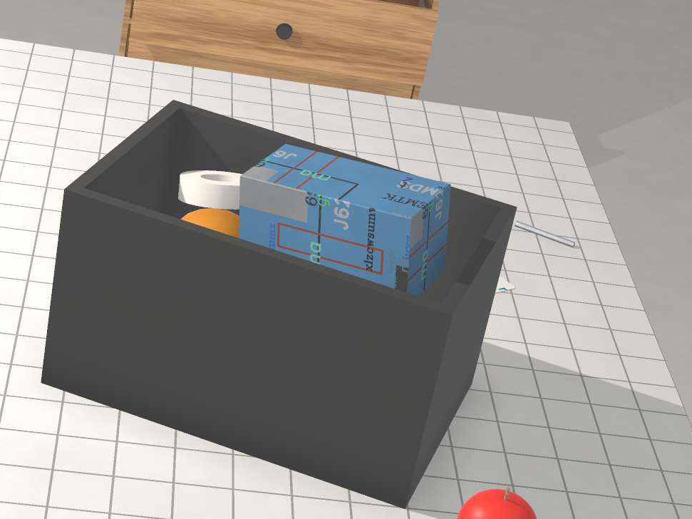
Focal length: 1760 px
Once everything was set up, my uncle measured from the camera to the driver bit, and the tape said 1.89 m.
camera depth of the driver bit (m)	1.89
